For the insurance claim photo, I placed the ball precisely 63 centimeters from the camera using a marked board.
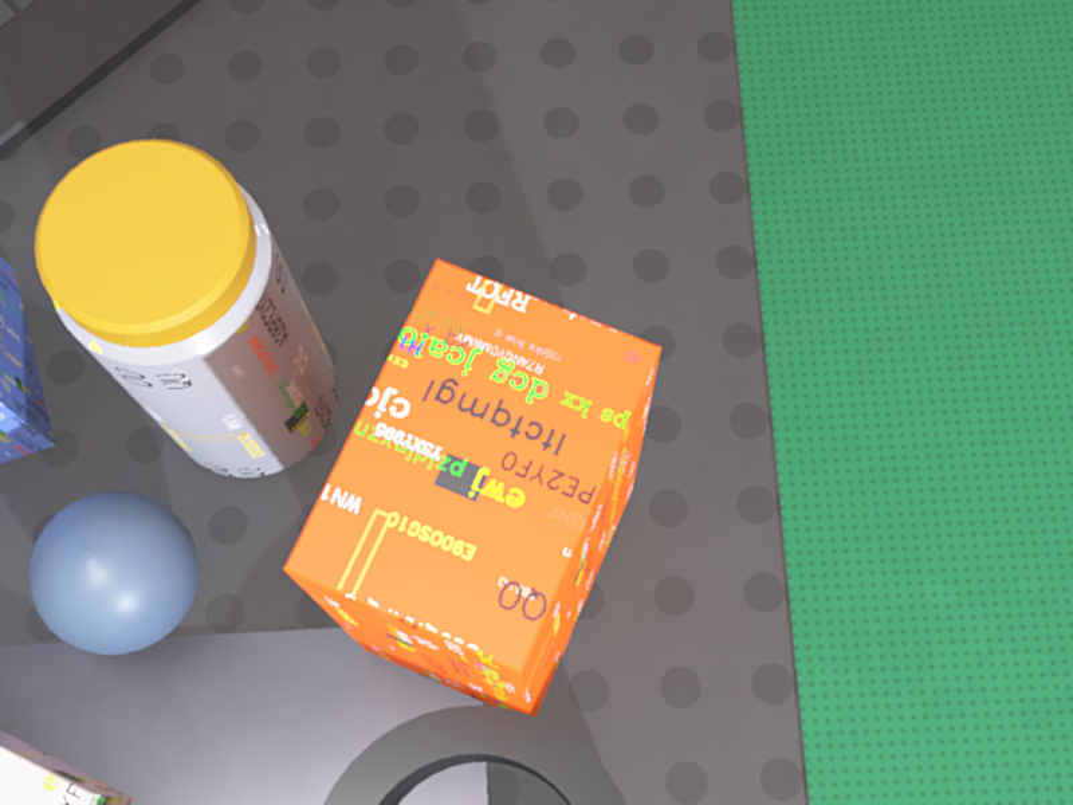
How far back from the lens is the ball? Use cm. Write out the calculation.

Depth ≈ 63.0 cm (given)
Answer: 63.0 cm
